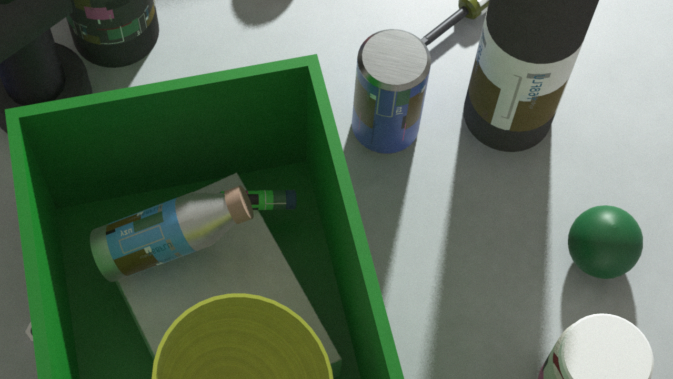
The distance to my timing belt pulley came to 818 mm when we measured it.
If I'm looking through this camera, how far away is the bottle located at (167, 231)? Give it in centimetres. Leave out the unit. 96.4
